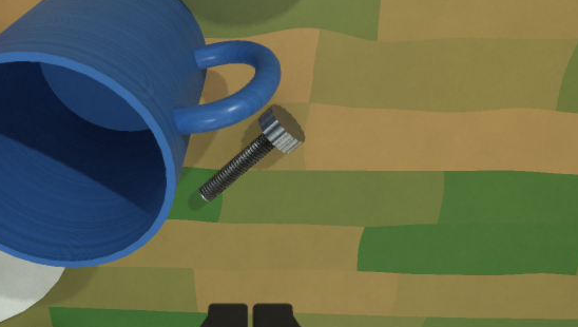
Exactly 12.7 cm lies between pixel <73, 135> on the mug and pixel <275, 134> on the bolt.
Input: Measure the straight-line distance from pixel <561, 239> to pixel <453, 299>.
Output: Straight line: 9.3 cm.
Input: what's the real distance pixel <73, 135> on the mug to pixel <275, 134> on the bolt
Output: Straight line: 12.7 cm.
